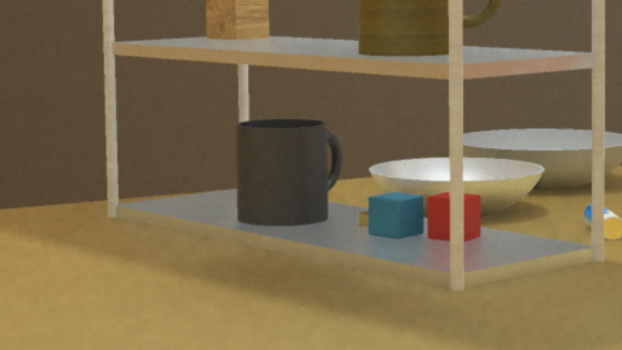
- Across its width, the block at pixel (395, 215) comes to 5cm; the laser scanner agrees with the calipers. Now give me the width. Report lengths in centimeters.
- 5cm
